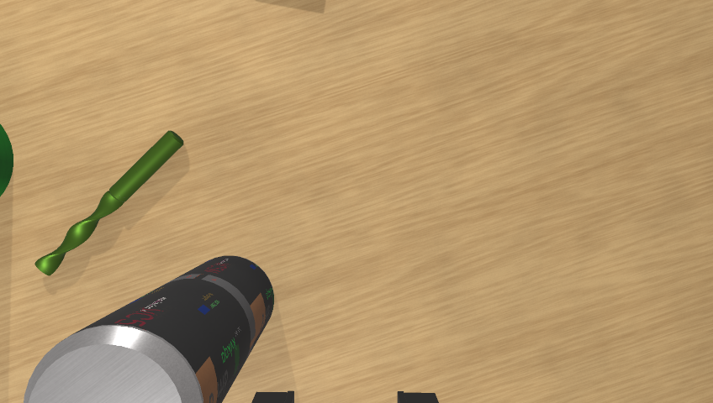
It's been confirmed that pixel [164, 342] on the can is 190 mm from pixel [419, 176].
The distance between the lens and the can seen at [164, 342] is 138 mm.
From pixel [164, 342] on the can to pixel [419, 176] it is 190 mm.
